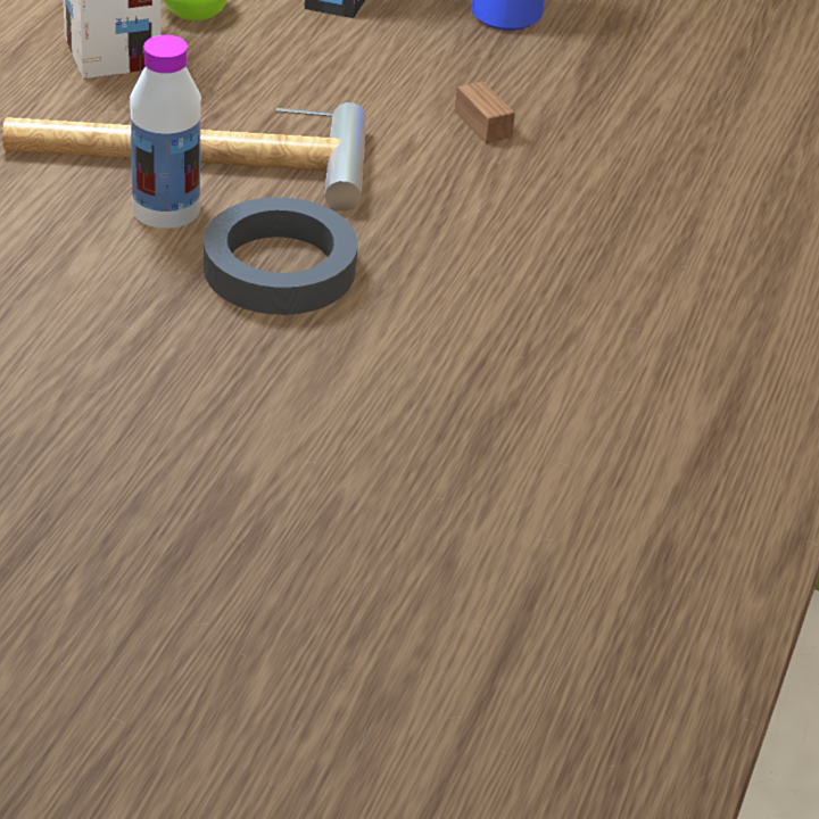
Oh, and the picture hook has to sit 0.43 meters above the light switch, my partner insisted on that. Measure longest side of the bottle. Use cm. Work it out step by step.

Distance ≈ 134.6 cm
Edges: (166, 35), (166, 228)
Apparent size = 228 − 35 = 193 px
Focal length ≈ 1880 px
True size = distance × apparent size / focal length = 134.6 × 193 / 1880 = 13.8 cm
